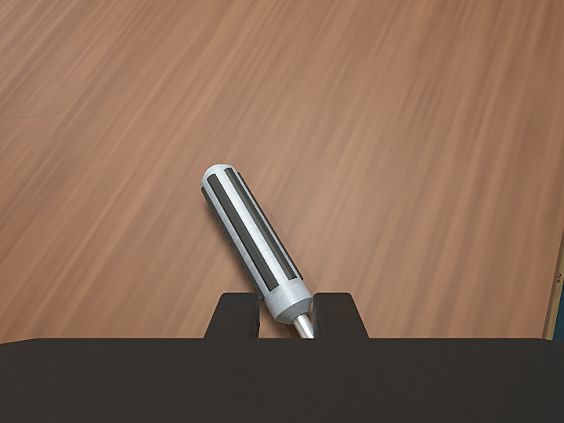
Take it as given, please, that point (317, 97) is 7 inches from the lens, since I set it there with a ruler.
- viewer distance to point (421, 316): 5 inches
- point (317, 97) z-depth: 7 inches
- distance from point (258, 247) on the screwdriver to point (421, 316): 2 inches
